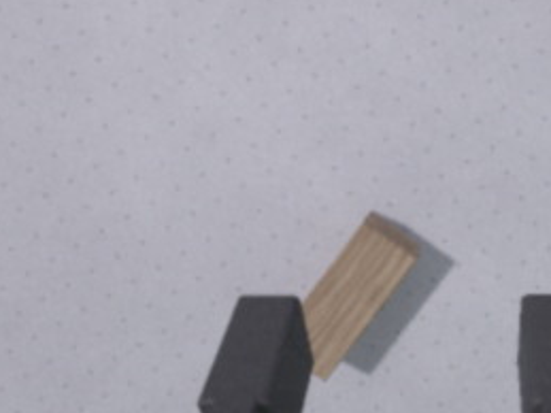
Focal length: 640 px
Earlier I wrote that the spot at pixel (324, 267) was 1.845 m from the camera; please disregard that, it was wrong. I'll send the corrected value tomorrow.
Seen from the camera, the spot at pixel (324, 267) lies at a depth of 0.315 m.
